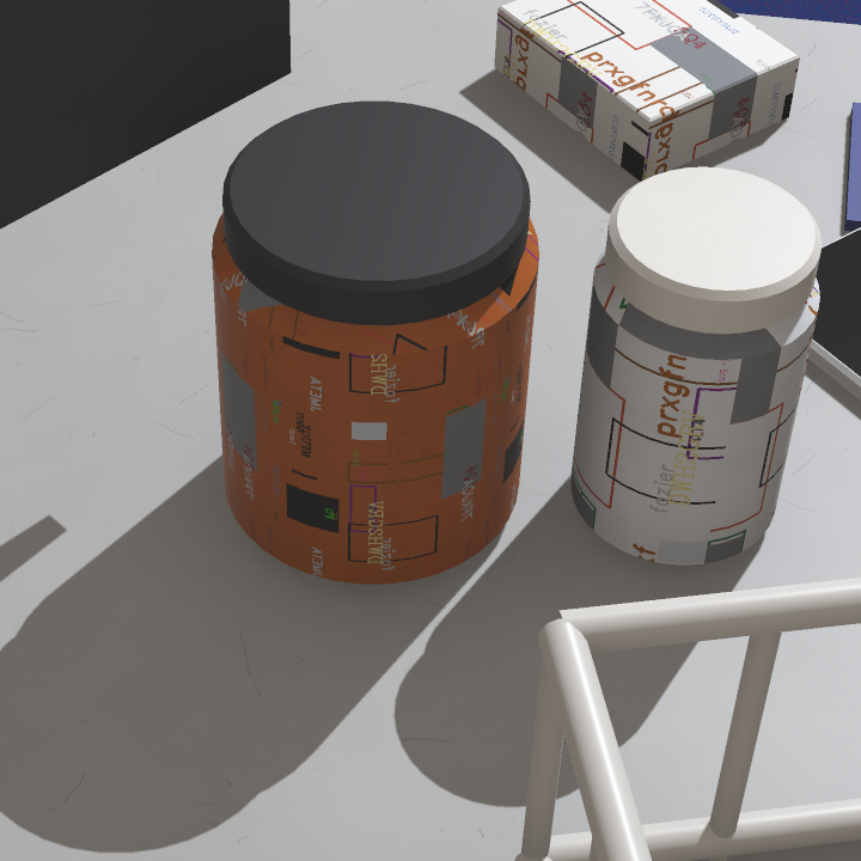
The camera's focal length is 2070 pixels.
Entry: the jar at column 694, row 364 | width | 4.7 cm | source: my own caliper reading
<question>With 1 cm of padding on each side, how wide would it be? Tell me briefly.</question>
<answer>That would be 6.7 cm.</answer>
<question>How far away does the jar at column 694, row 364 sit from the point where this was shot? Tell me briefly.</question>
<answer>The camera is separated from the jar at column 694, row 364 by 43.1 cm.</answer>
